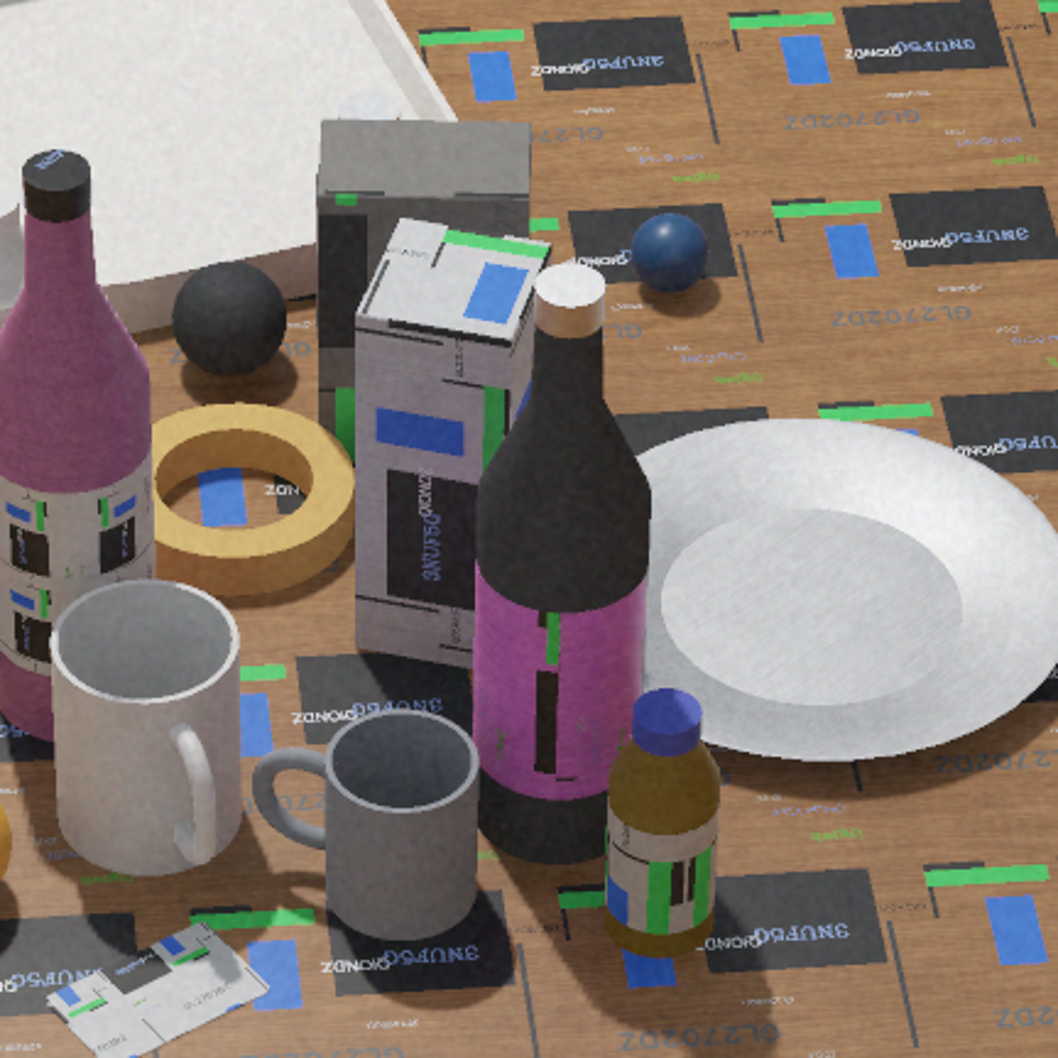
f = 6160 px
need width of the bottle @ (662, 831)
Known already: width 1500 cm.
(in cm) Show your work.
1500 cm can't be right, so I'll go by the picture.
Depth ≈ 268.7 cm
Edges: (609, 820), (717, 825)
Size in pixels = √((717 - 609)² + (825 - 820)²) = 108 px
Actual size = depth · size in pixels / focal length = 268.7 · 108 / 6160 = 4.7 cm
